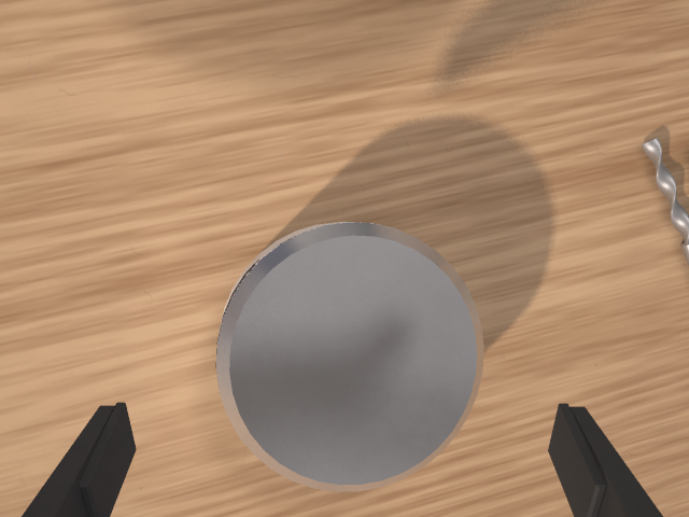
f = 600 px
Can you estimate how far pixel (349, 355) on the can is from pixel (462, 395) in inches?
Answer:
1.5
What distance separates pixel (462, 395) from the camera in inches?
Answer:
7.5
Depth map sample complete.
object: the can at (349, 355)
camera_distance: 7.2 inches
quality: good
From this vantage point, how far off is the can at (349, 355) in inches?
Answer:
7.2
